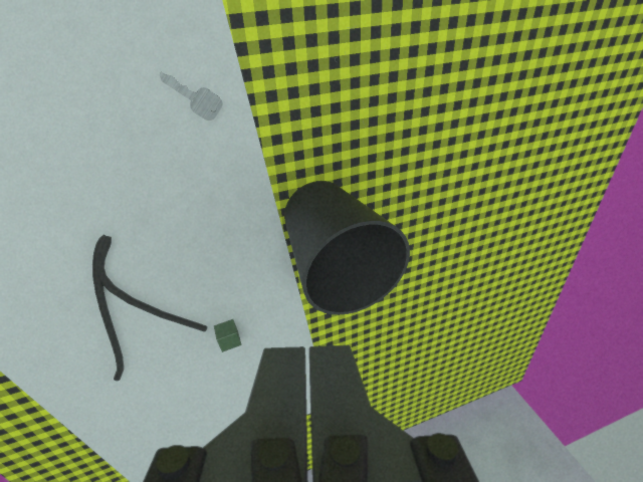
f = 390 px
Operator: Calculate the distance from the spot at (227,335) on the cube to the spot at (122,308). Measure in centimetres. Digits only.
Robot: 10.2
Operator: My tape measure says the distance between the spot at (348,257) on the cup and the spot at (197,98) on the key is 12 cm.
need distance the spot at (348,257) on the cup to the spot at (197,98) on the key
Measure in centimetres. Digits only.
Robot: 12
